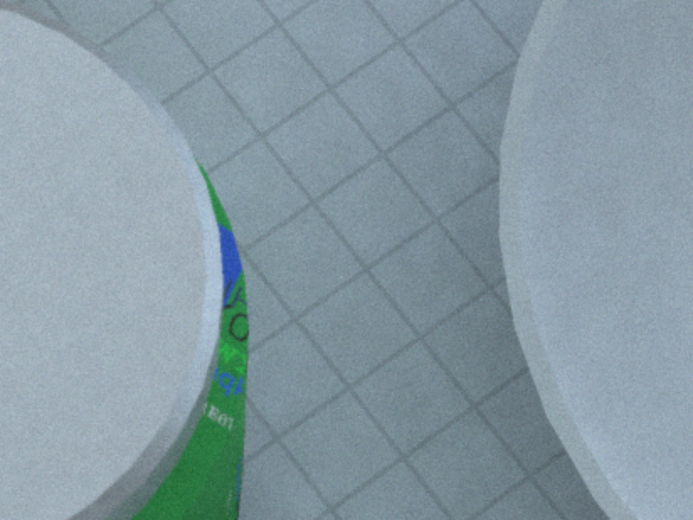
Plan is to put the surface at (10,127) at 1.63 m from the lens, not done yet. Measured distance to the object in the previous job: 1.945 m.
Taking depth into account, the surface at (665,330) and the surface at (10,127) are 0.128 m apart.
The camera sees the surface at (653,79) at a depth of 0.475 m.
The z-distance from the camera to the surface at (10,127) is 0.382 m.
